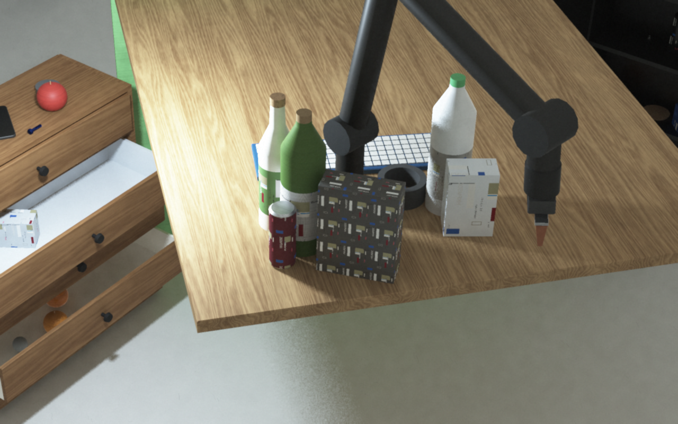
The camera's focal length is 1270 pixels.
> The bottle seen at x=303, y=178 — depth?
It's about 2.43 meters away.
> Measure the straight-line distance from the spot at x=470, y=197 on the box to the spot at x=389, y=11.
Roughly 0.44 meters.
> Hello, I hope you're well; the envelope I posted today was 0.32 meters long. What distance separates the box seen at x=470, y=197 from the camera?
It's about 2.55 meters away.
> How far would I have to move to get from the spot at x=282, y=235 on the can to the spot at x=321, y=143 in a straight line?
Around 0.19 meters, point to point.
